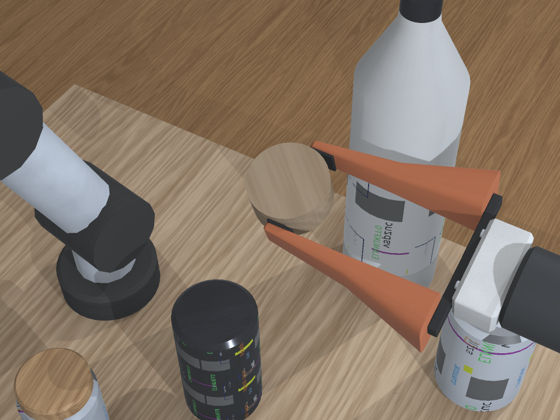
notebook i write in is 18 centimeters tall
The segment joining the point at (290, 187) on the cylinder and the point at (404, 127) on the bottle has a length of 16.6 centimeters.
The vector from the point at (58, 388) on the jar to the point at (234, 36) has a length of 146.8 centimeters.
